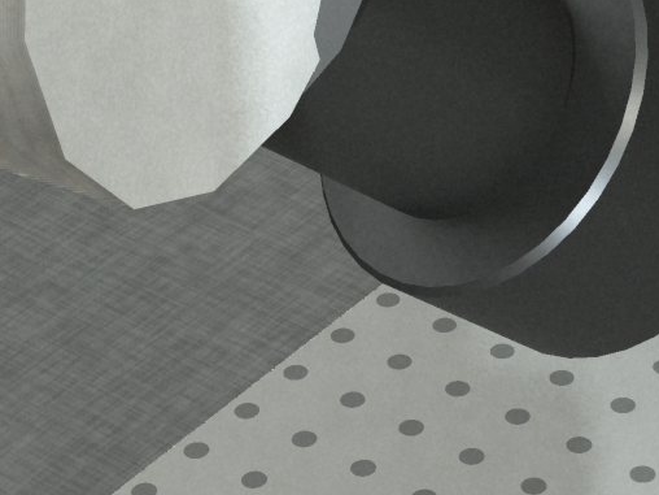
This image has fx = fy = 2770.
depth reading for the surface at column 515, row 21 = 20.8 inches
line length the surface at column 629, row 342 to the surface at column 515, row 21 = 3.2 inches
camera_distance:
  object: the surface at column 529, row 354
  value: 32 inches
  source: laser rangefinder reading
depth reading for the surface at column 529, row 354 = 32 inches
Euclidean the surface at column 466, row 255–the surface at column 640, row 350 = 10.7 inches
